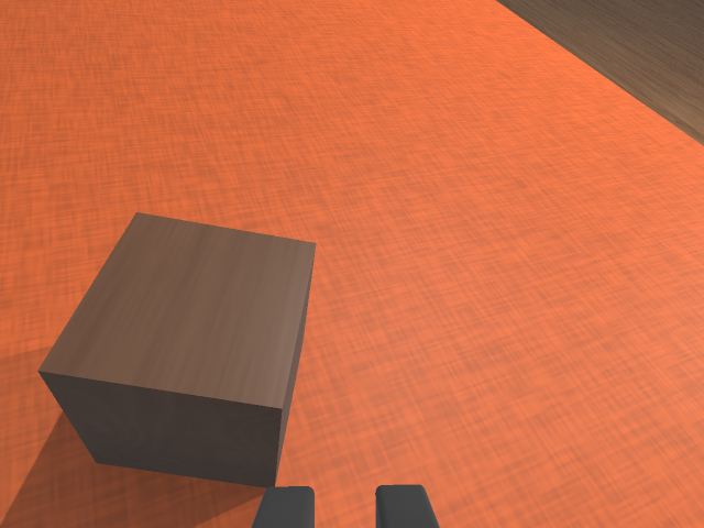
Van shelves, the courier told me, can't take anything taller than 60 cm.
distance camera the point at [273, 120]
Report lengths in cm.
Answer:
Somewhere near 33.3 centimetres.
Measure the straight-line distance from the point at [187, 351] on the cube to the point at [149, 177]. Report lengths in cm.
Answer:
Estimated: 17.4 centimetres.
